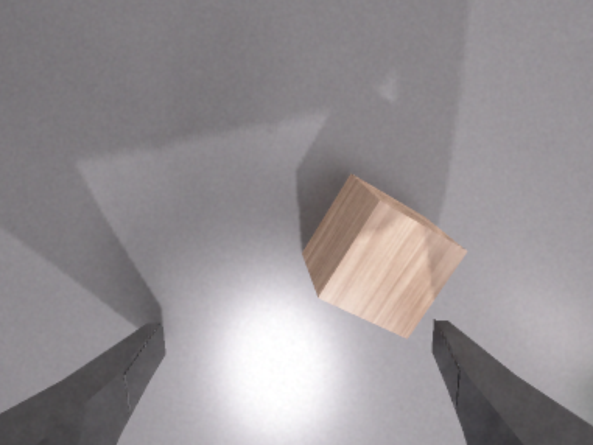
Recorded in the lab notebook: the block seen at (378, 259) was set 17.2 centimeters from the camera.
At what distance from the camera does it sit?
17.2 centimeters

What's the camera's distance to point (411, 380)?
24.8 centimeters

